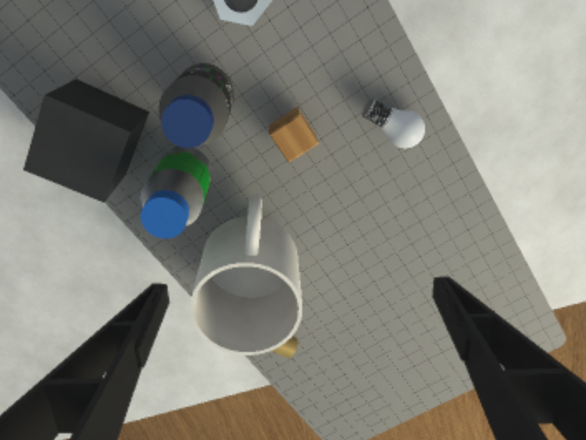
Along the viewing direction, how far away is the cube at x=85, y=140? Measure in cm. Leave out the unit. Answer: 33.4
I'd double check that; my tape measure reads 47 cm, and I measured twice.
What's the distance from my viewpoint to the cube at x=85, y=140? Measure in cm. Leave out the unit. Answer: 47
